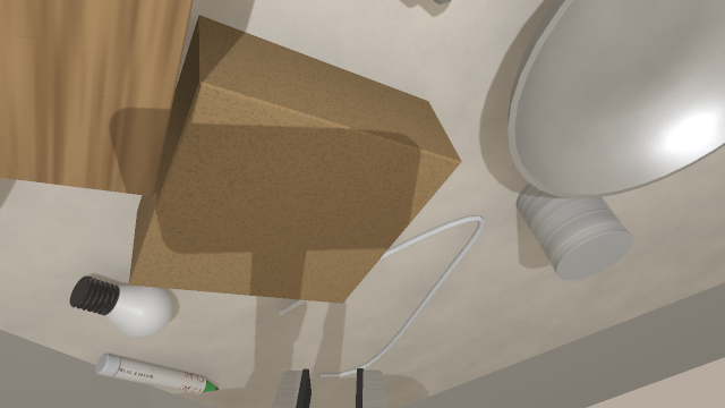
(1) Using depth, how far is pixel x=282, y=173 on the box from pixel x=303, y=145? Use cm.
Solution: 1.5 centimetres
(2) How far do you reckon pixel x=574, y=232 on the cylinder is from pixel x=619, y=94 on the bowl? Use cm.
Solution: 7.5 centimetres
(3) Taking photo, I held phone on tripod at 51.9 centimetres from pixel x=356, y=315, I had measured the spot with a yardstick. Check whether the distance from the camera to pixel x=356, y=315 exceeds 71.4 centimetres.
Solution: nope
